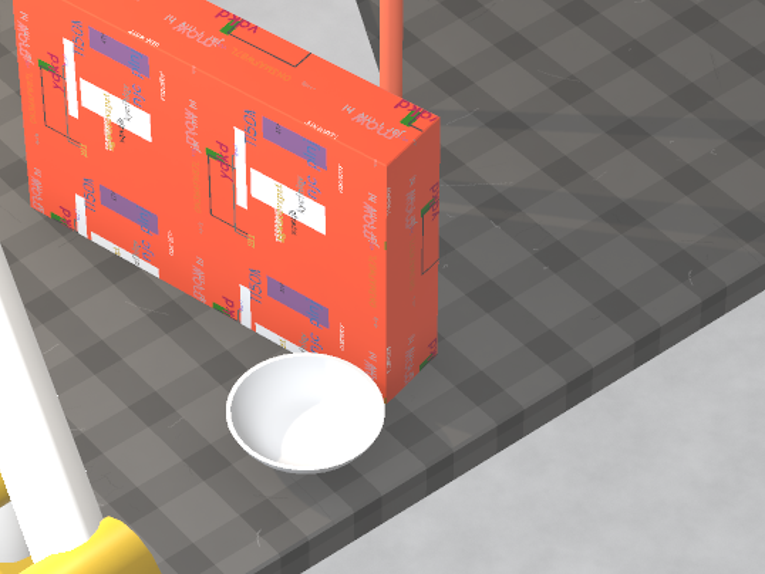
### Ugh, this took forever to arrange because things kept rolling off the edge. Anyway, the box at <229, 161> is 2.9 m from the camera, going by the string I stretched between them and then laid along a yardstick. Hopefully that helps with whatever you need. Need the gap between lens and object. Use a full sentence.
The distance between the lens and the box at <229, 161> is 2.9 m.

